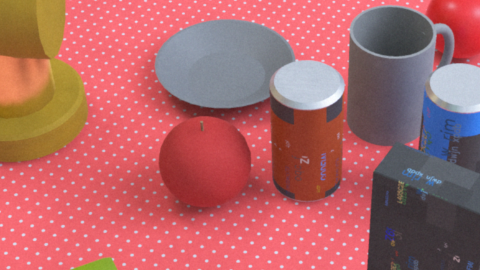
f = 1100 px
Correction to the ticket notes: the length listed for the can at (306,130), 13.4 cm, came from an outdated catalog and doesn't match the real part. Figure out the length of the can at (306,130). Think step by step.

Distance ≈ 99.6 cm
Opposite edges: (306, 60), (306, 201)
Size in pixels = 201 − 60 = 141 px
Physical size = distance × size in pixels ÷ focal length = 99.6 × 141 ÷ 1100 = 12.8 cm
